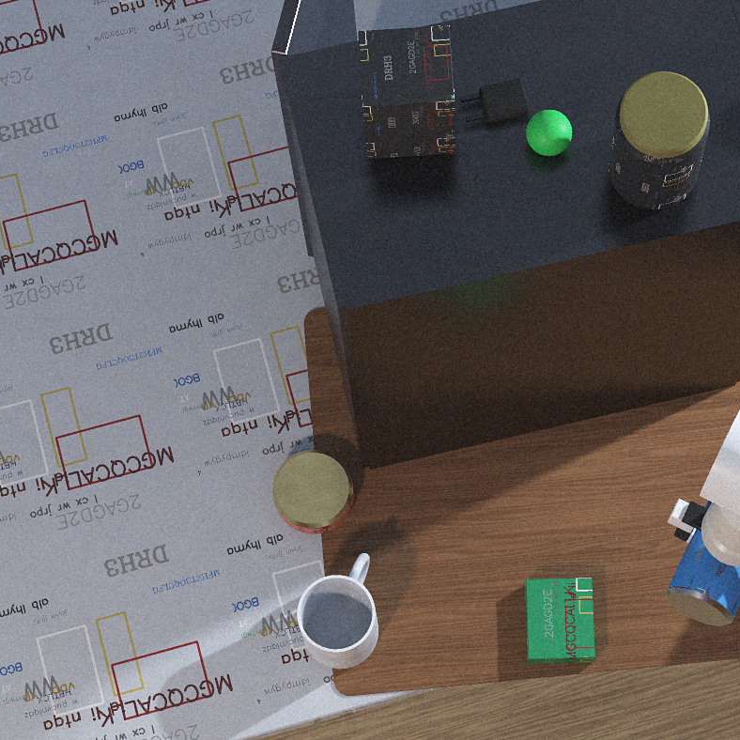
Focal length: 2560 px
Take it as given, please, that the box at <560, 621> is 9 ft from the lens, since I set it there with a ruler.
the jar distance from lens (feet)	7
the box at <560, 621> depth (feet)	9
